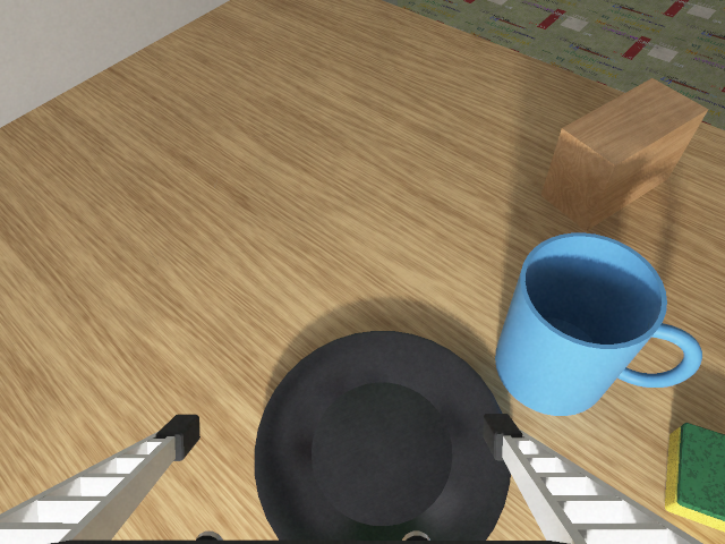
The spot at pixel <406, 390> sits 0.396 metres from the camera.
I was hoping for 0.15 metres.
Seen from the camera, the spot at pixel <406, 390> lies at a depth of 0.396 metres.
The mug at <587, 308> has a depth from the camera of 0.394 metres.
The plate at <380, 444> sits 0.374 metres from the camera.
